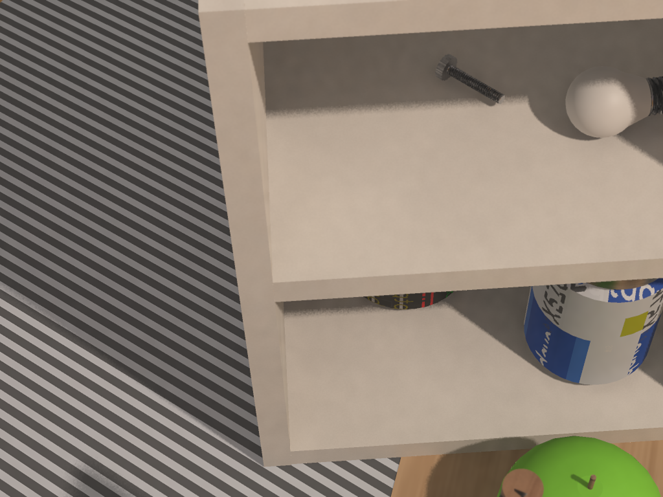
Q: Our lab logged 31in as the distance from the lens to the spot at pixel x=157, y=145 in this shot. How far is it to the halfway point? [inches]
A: 15.5
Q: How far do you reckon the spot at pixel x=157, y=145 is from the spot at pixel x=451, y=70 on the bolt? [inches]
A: 10.4
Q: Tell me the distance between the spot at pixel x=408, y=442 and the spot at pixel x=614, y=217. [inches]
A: 6.9
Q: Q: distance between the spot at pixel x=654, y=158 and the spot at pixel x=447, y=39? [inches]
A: 4.5
